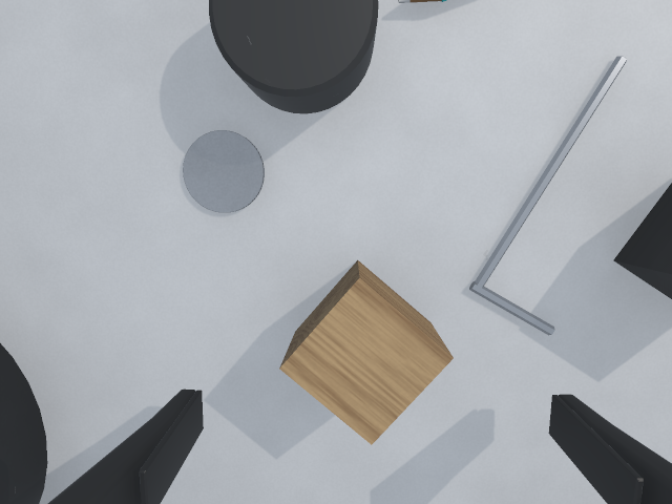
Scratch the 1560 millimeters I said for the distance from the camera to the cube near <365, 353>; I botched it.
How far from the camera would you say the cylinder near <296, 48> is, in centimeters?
The cylinder near <296, 48> sits about 10.6 centimeters away.
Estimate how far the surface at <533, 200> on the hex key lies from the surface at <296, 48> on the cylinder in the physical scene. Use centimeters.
About 8.1 centimeters, straight-line.
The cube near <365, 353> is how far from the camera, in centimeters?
Estimated at 10.8 centimeters.
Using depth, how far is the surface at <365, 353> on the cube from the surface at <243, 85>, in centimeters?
Roughly 8.8 centimeters.
